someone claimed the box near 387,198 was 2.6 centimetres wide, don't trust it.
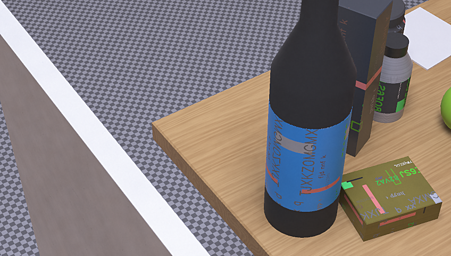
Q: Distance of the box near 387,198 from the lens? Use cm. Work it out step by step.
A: Real size ≈ 9.1 cm
Edges: (344, 210), (429, 184)
Size in the image = √((429 − 344)² + (210 − 184)²) = 89 px
Focal length ≈ 810 px
Depth = focal length × real size / size in the image = 810 × 9.1 / 89 = 82.8 cm
